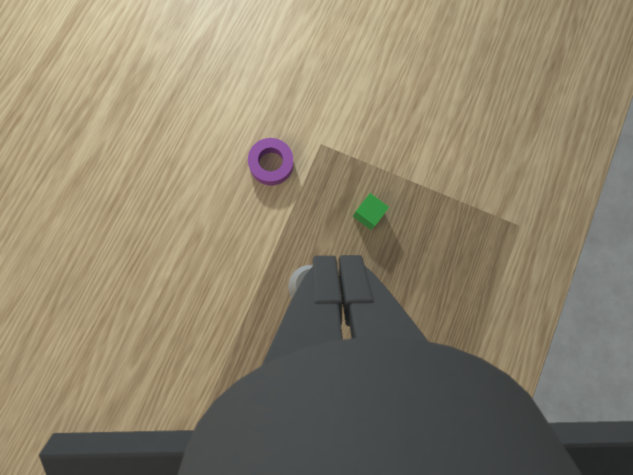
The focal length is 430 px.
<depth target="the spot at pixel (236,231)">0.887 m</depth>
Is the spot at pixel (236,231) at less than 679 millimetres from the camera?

No

